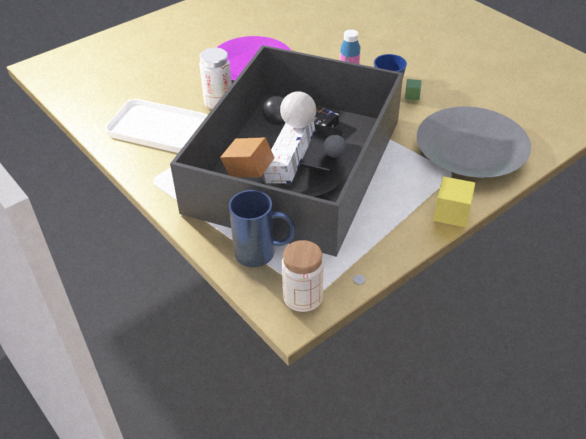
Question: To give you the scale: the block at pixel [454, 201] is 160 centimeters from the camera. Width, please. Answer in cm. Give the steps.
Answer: Distance from the camera ~ 160.0 cm, as given
Edges: (437, 198), (470, 205)
Size in pixels = sqrt((470 - 437)**2 + (205 - 198)**2) = 34 px
Focal length ~ 700 px
True size = distance from the camera * size in pixels / focal length = 160.0 * 34 / 700 = 7.8 cm
